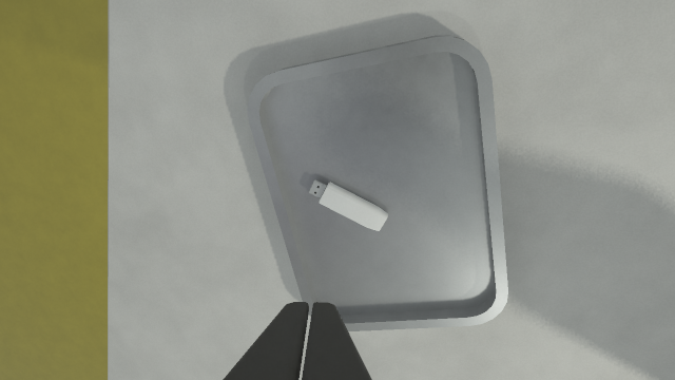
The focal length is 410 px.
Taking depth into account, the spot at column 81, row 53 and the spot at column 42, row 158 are 414 millimeters apart.
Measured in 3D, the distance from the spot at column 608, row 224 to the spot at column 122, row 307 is 293 millimeters.
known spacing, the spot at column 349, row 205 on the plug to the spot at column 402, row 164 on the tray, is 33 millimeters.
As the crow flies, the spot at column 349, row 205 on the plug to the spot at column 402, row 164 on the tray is 33 millimeters.
